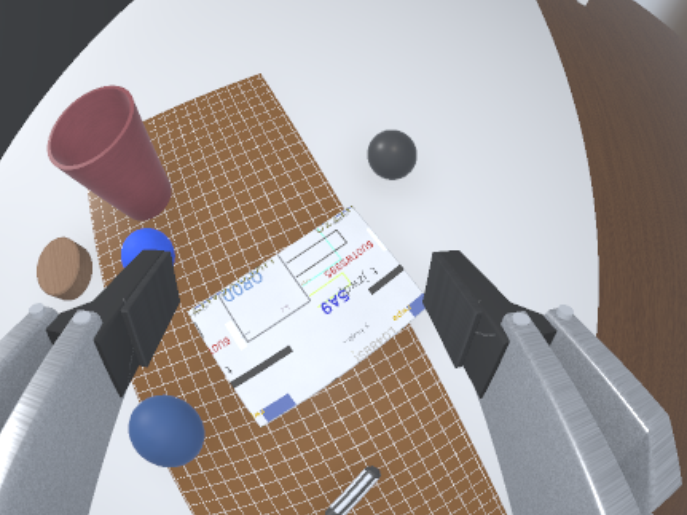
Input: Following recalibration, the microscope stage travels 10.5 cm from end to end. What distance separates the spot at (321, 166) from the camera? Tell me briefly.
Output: Estimated at 28.6 cm.
